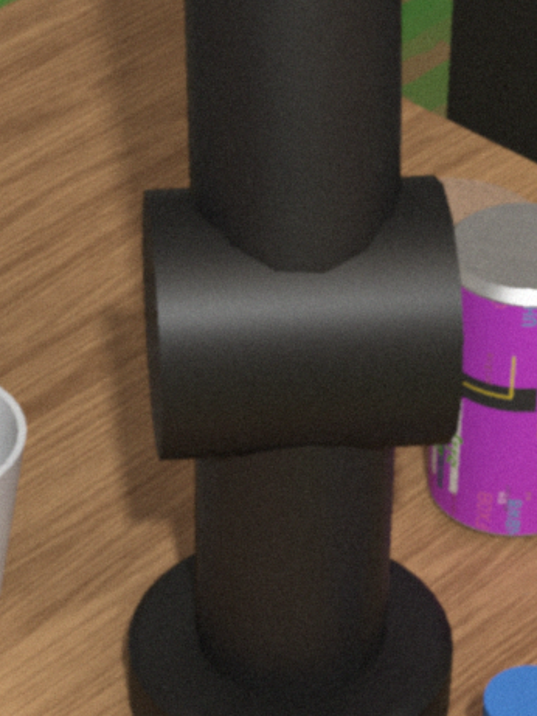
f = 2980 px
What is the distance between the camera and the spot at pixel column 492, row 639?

1145 mm

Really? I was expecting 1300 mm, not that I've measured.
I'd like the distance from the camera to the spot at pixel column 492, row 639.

1145 mm

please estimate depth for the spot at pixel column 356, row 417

981 mm

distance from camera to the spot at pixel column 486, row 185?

1384 mm

